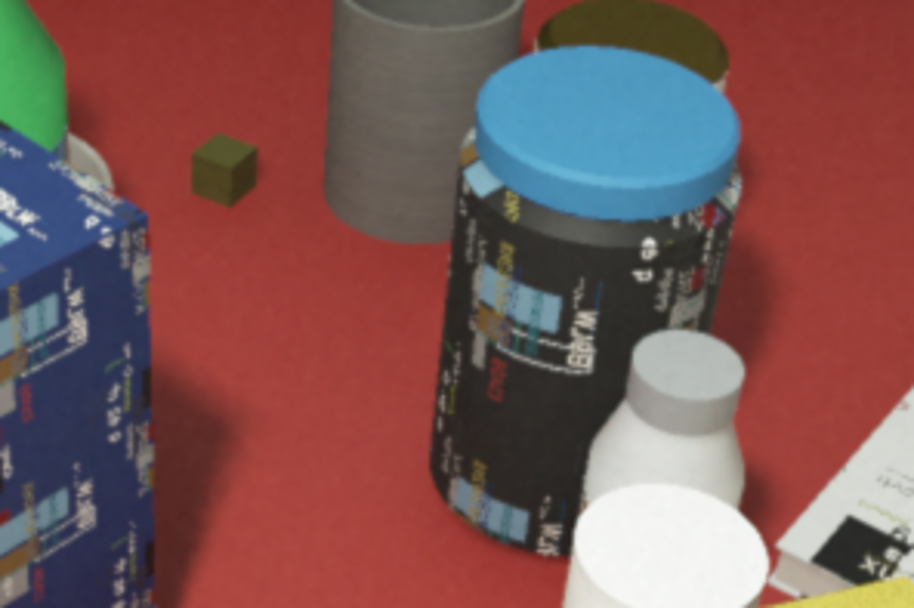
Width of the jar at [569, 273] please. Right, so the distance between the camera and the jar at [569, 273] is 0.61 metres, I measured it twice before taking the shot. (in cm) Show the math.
Distance = 61.0 cm (your figure)
Opposite edges: (447, 272), (707, 328)
Size in the image = sqrt((707 - 447)^2 + (328 - 272)^2) = 266 px
Focal length: about 1890 px
True size = distance * size in the image / focal length = 61.0 * 266 / 1890 = 8.6 cm
